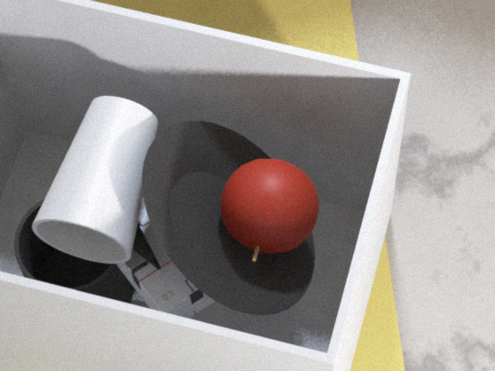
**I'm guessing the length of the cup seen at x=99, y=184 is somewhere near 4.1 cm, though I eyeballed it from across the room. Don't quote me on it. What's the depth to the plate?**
97.6 cm

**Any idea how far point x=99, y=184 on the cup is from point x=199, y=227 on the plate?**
7.3 cm

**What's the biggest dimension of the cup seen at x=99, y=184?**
10.9 cm

